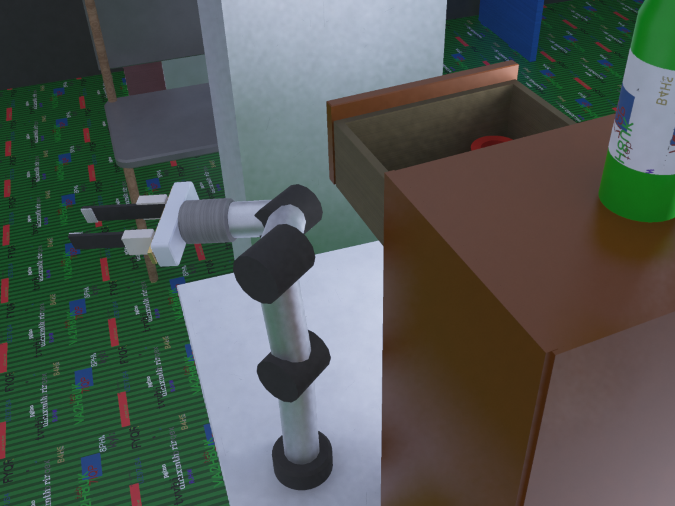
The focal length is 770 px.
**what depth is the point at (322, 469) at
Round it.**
0.96 metres

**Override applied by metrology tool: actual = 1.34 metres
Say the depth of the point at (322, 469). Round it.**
1.34 metres

